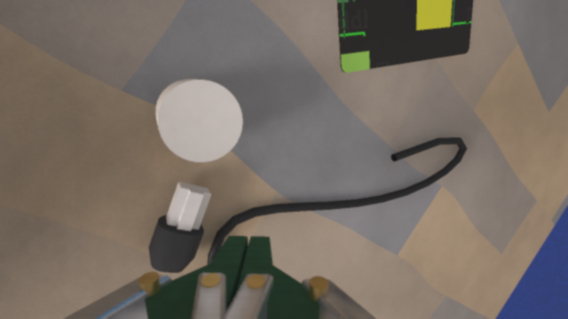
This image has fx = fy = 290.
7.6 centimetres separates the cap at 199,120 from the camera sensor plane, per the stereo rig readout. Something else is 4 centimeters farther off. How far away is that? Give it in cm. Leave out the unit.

11.6

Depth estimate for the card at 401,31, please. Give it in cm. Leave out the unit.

12.2

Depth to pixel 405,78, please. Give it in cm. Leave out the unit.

13

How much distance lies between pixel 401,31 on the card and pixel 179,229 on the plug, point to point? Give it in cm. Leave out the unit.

11.7

